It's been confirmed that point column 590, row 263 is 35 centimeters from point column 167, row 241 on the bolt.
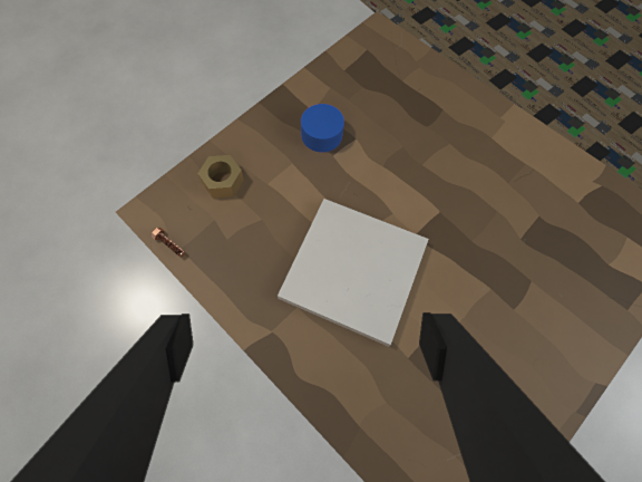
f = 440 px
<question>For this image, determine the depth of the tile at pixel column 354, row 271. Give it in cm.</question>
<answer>35.2</answer>
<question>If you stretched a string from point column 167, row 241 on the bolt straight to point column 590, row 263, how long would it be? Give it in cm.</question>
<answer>35</answer>
